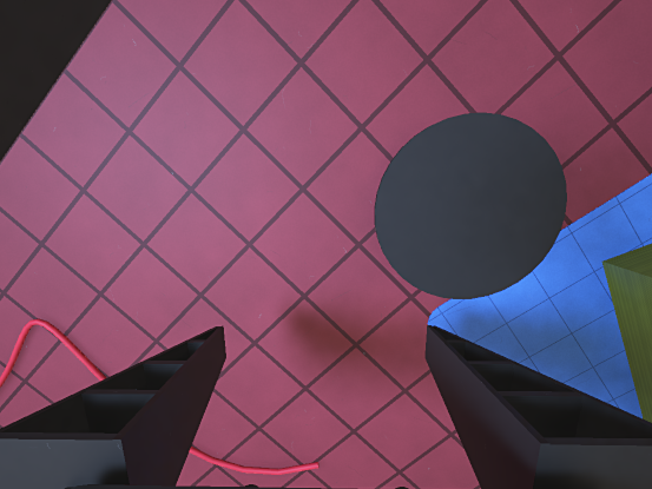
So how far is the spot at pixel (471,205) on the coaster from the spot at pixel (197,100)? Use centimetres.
16.3 centimetres
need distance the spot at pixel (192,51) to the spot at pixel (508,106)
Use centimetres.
17.2 centimetres
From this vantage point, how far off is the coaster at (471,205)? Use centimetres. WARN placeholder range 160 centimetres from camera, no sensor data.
19 centimetres
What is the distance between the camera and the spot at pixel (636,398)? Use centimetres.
22 centimetres
